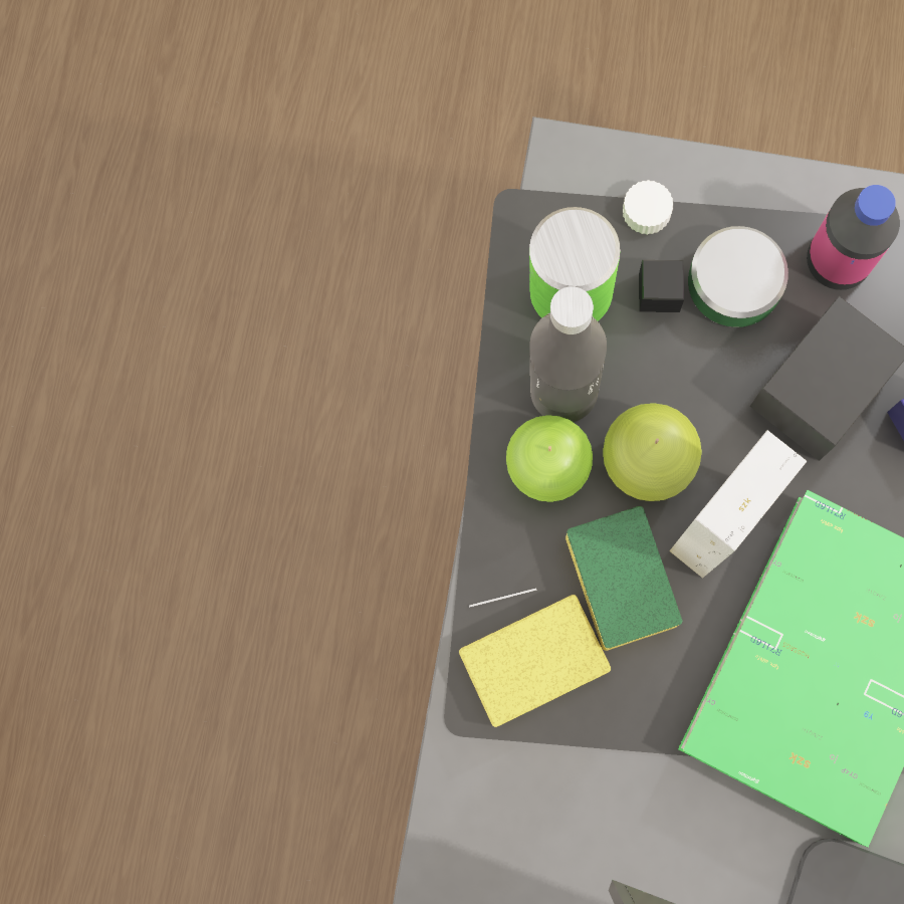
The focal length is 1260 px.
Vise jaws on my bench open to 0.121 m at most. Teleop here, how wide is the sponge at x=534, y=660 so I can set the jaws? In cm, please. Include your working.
Depth ≈ 103.8 cm
Edges: (515, 622), (552, 698)
Apparent size = √((552 − 515)² + (698 − 622)²) = 85 px
Real size = depth × apparent size ÷ focal length = 103.8 × 85 ÷ 1260 = 7.0 cm
